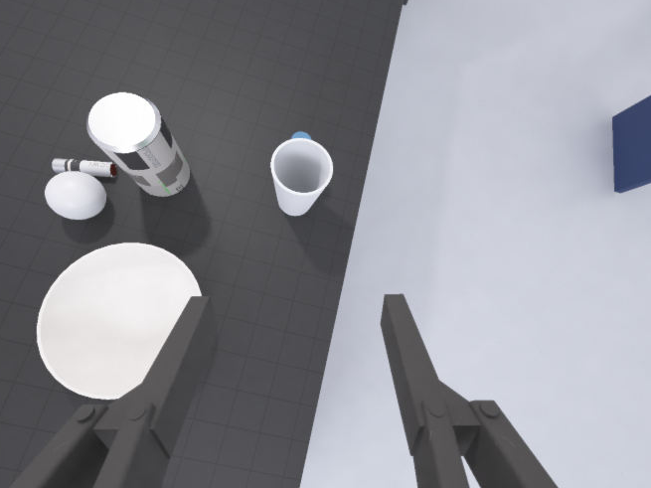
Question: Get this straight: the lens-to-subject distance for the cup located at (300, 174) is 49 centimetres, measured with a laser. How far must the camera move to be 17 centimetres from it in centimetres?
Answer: 32

